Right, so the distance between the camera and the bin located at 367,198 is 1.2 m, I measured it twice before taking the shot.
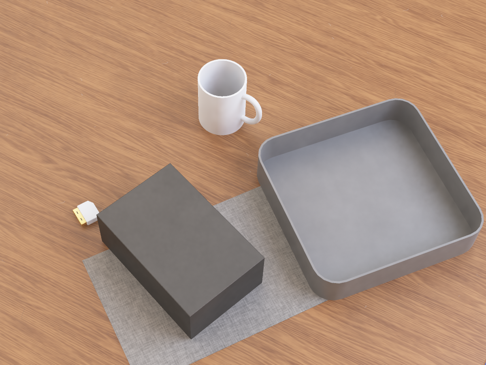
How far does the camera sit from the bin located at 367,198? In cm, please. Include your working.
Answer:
Distance ≈ 120.0 cm, as given
There's nothing to calculate: the depth is 120.0 cm.
